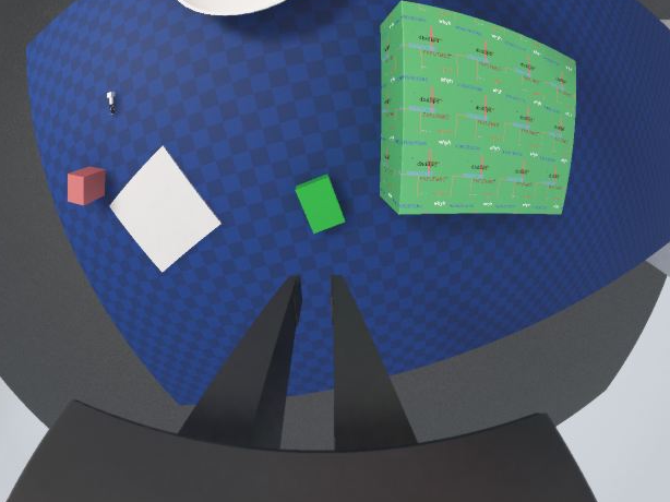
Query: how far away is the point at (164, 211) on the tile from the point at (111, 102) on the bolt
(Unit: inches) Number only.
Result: 5.6
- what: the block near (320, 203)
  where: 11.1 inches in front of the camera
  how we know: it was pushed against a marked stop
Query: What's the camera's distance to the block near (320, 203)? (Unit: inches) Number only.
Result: 11.1
